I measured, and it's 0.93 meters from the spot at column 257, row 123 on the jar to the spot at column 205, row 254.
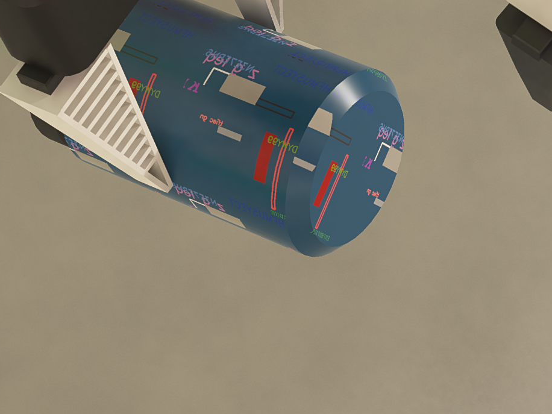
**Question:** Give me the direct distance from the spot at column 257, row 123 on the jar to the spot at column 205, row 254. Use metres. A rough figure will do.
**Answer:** 0.93 meters

